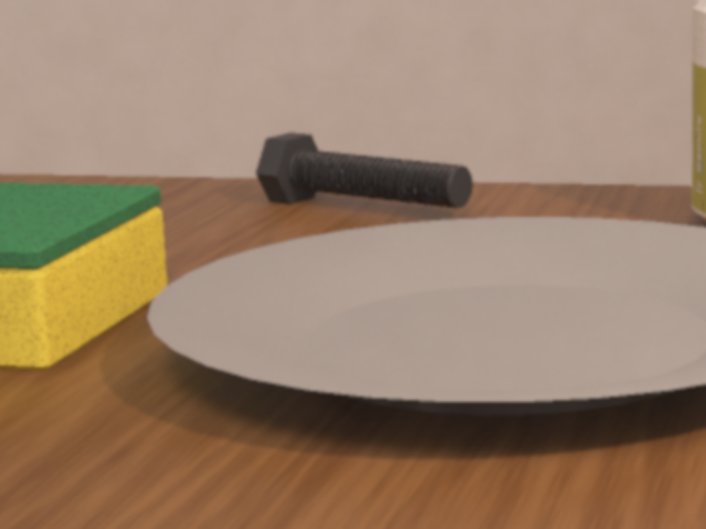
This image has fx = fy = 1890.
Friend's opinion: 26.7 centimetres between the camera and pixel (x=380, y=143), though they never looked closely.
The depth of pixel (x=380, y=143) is 325.9 centimetres.
